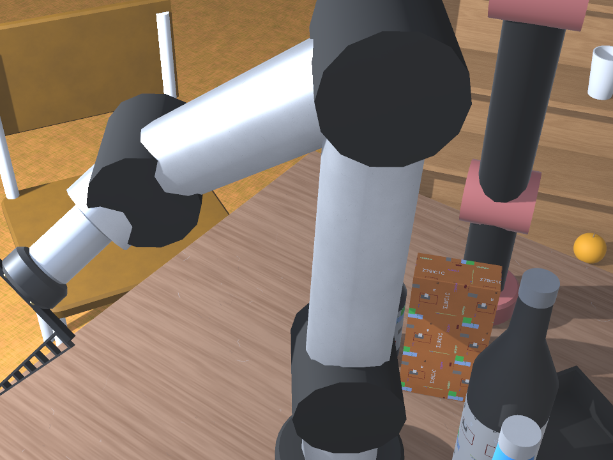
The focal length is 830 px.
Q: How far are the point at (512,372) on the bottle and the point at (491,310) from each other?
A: roughly 158 millimeters
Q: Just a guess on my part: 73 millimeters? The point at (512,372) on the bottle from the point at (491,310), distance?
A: roughly 158 millimeters
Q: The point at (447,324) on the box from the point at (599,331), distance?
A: Around 274 millimeters, point to point.
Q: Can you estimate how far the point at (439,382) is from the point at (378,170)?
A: roughly 421 millimeters
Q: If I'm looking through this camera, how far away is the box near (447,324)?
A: Approximately 878 millimeters.
